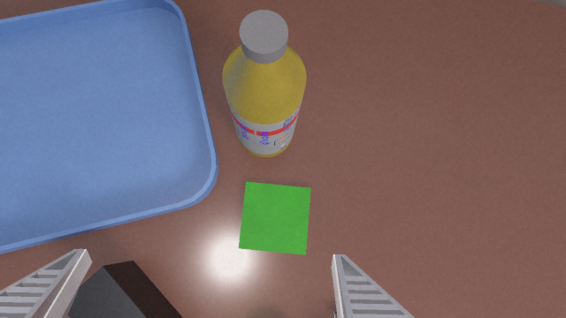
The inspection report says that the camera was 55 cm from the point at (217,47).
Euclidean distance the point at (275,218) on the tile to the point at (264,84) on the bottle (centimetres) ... 23.6
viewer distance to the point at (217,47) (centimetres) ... 55
